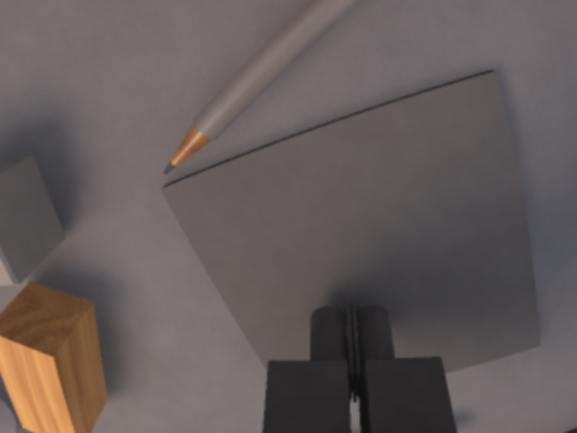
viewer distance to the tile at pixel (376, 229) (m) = 0.13
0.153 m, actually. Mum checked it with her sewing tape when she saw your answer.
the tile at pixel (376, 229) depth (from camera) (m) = 0.153
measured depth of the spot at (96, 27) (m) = 0.136
